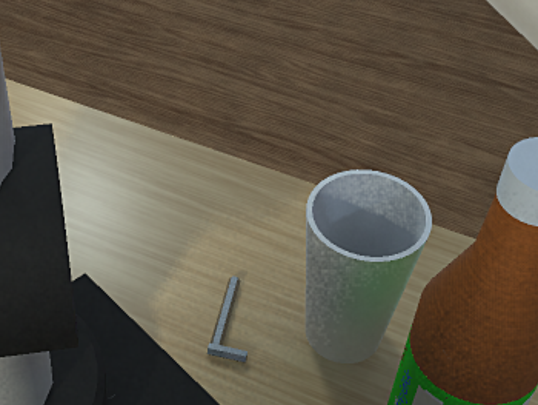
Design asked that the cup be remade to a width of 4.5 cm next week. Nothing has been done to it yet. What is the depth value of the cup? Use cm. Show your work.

True size ~ 5.7 cm
Endpoints: (305, 265), (413, 267)
Size in the image = sqrt((413 - 305)**2 + (267 - 265)**2) = 108 px
Focal length ~ 960 px
Depth = focal length * true size / size in the image = 960 * 5.7 / 108 = 50.7 cm
